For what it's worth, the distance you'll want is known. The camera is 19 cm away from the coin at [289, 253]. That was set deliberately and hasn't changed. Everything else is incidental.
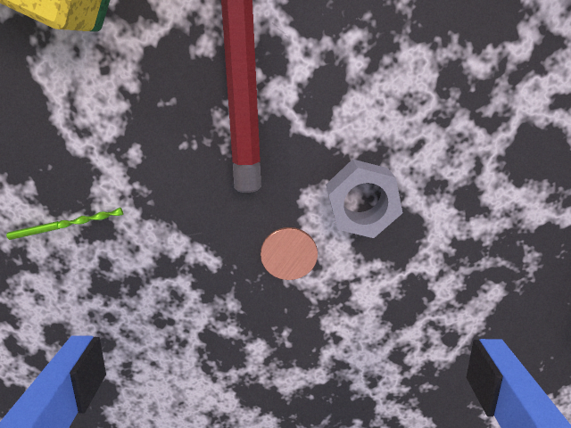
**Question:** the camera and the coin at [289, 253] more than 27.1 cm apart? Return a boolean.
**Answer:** false

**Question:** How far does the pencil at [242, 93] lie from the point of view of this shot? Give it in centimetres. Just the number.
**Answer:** 15.8

